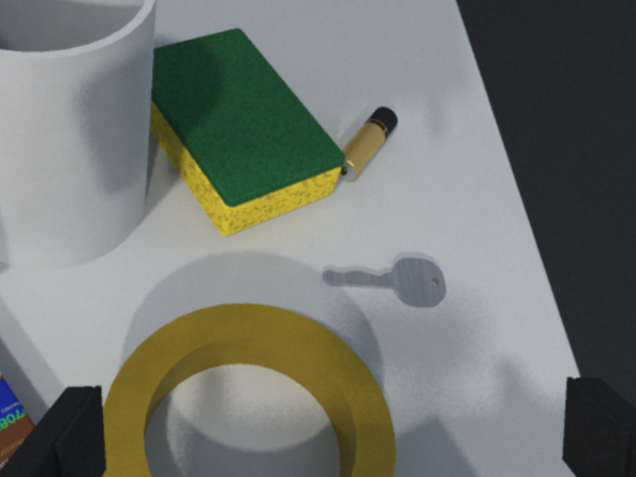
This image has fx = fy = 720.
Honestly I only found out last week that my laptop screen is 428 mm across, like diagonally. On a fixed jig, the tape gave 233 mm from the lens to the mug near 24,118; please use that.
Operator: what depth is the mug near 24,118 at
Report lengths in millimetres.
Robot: 233 mm.
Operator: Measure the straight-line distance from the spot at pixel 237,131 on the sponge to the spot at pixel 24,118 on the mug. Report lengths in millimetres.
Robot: 118 mm.
